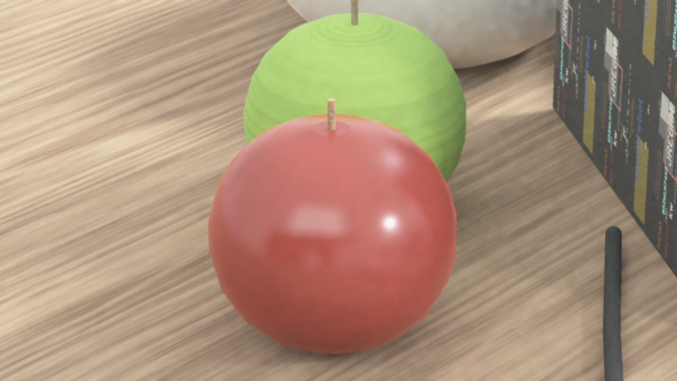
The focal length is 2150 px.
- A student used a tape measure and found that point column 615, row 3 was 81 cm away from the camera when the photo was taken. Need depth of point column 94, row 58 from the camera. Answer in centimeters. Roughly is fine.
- 96 cm
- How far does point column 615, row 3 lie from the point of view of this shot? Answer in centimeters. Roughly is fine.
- 81 cm
